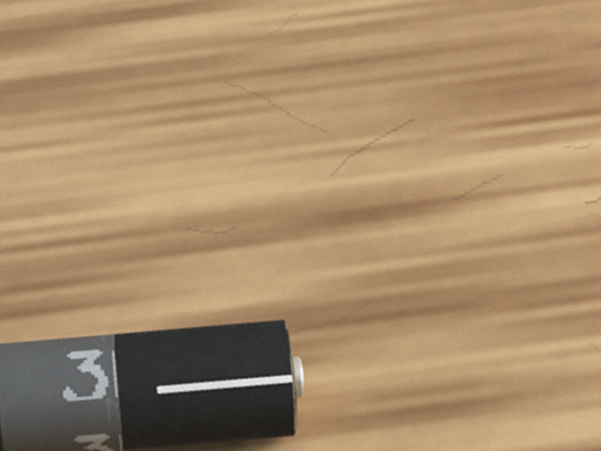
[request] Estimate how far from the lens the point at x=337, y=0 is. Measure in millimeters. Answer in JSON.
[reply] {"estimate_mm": 333}
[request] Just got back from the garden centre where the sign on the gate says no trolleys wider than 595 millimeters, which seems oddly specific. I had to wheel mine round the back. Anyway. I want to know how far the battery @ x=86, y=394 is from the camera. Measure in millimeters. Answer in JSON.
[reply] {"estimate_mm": 272}
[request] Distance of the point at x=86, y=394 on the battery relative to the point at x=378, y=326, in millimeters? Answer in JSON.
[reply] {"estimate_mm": 43}
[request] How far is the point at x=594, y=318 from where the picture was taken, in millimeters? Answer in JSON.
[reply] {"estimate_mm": 296}
